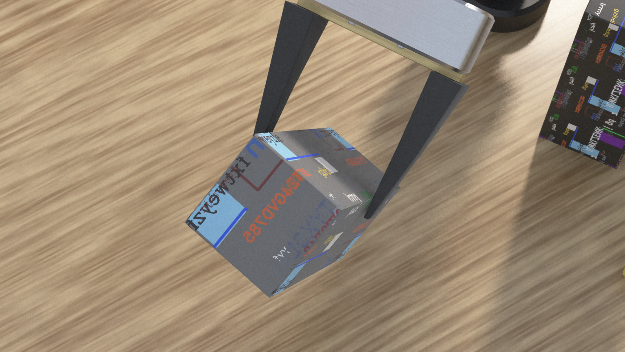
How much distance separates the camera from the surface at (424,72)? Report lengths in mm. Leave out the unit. 1153
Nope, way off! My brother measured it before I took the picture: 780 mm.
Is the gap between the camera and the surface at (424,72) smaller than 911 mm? yes
